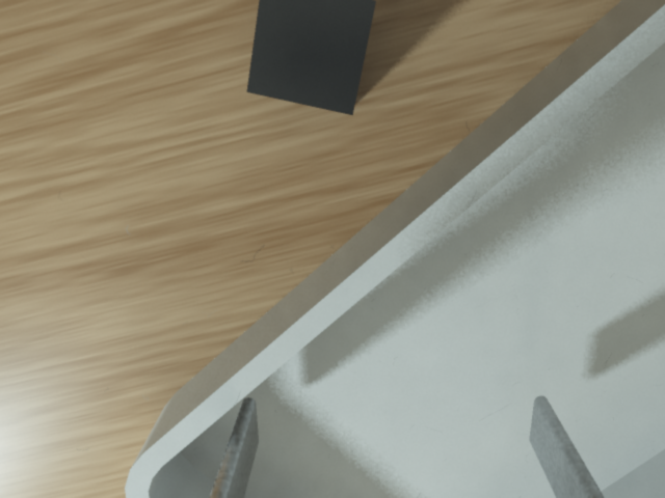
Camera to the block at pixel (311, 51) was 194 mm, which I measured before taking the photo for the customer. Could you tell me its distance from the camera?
194 mm.
